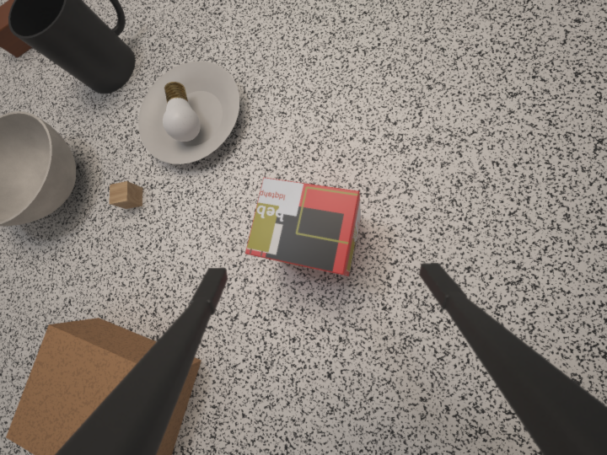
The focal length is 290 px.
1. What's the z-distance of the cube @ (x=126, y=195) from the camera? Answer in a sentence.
The depth is 36.2 centimetres.
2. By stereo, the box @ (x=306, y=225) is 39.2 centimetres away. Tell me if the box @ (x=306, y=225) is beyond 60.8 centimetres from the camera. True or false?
False
